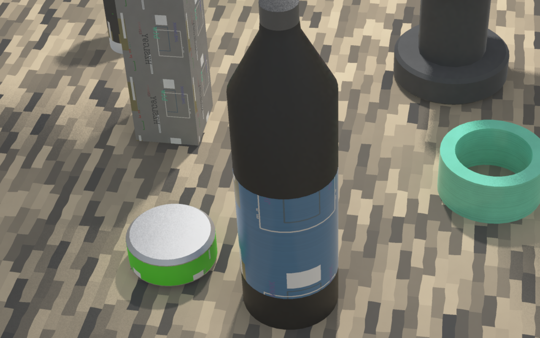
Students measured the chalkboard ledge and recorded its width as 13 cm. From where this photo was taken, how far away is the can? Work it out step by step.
Physical span ≈ 8.3 cm
Edge pixels: (127, 249), (216, 240)
Apparent span = √((216 − 127)² + (249 − 240)²) = 89 px
Focal length ≈ 1070 px
Depth = focal length × physical span / apparent span = 1070 × 8.3 / 89 = 99.8 cm
